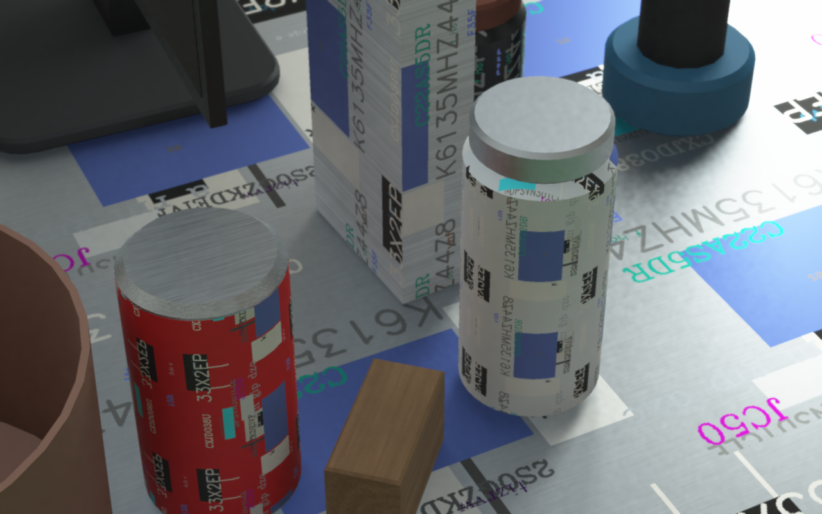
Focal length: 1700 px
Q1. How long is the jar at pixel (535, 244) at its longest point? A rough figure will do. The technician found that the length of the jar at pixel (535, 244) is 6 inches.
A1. 6 inches

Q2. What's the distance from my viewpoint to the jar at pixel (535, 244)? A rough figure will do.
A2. 27 inches

